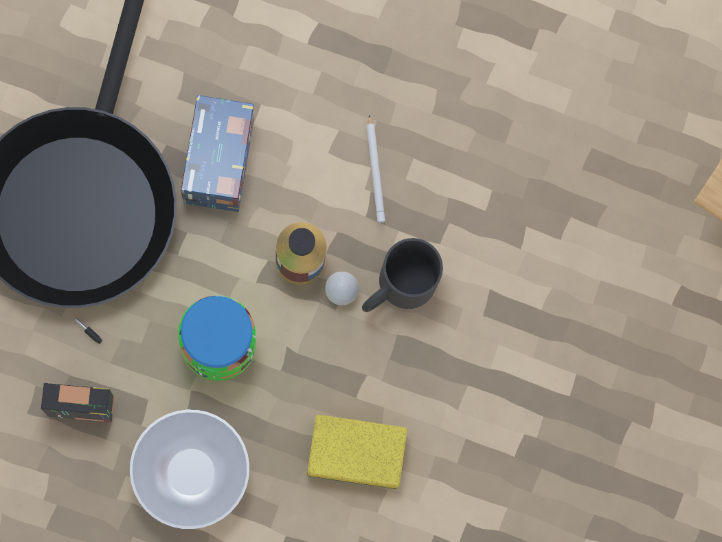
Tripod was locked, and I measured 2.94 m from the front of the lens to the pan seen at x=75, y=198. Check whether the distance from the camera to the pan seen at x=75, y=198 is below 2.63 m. no
